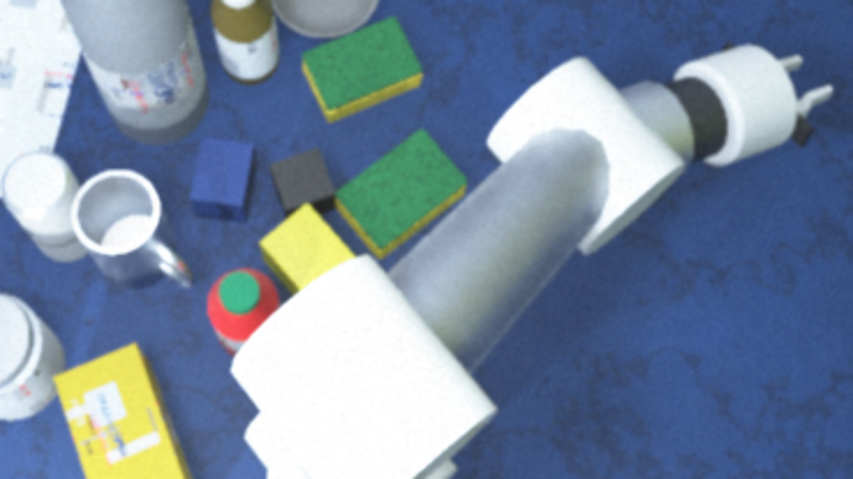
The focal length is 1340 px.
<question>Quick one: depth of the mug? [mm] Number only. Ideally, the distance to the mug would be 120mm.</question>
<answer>1130</answer>
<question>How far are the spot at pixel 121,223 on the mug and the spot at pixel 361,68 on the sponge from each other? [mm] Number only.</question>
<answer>243</answer>
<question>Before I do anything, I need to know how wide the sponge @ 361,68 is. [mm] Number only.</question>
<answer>64</answer>
